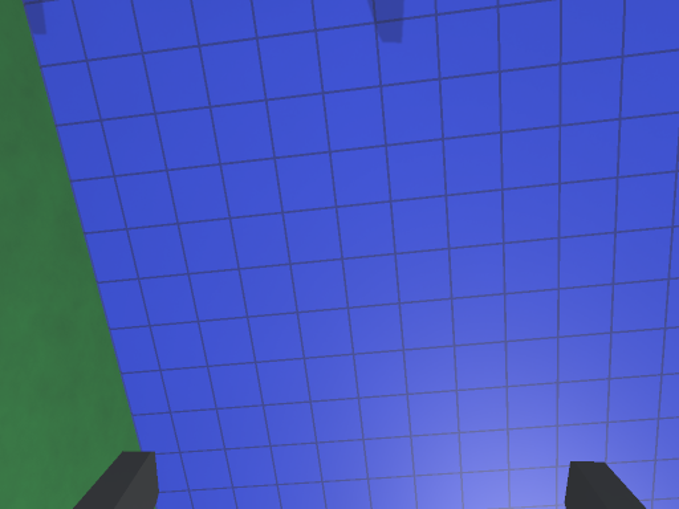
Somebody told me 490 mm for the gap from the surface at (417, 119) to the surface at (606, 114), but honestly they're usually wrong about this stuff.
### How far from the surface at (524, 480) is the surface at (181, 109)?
They're about 182 mm apart.

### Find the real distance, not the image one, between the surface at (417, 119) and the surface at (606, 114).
57 mm

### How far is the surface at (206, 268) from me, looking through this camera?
About 167 mm from the camera.

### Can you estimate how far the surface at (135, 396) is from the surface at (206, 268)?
It comes to 60 mm.

